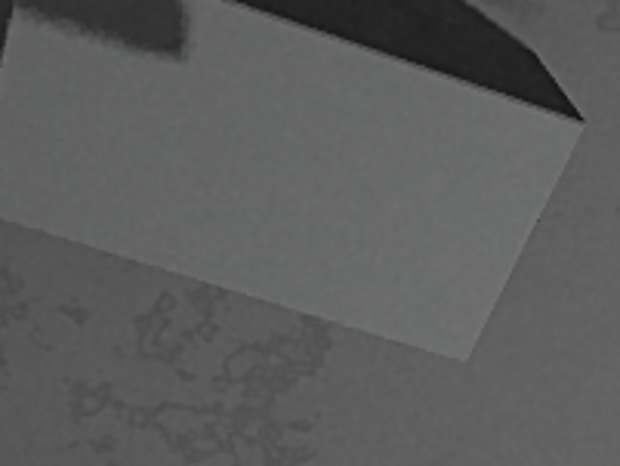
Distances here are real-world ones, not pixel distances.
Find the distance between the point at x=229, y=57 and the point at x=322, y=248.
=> 2 inches
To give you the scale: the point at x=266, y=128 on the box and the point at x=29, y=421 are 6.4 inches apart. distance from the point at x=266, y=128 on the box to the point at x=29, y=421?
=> 6.4 inches
